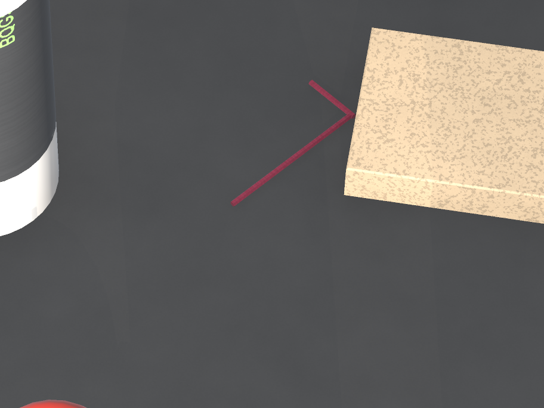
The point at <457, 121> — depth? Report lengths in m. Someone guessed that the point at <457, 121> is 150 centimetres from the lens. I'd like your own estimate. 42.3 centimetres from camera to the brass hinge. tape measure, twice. 1.27 metres
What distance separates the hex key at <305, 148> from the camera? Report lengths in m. 1.28 metres
